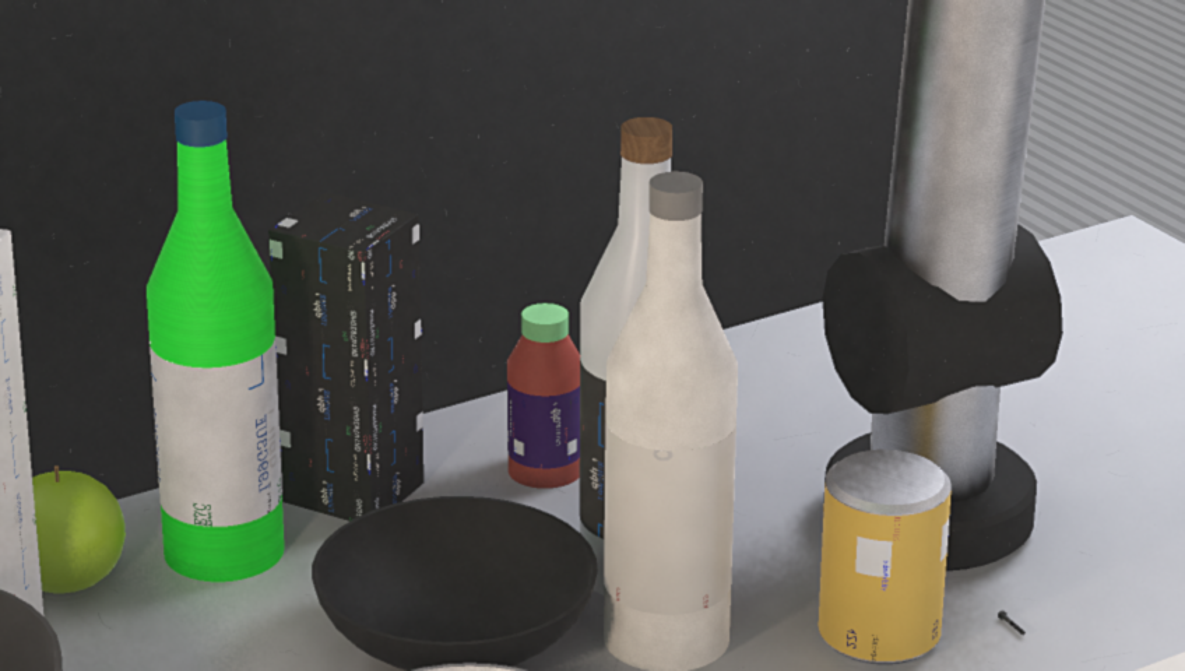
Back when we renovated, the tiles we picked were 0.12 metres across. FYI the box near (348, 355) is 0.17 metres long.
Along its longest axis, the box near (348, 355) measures 0.17 metres.
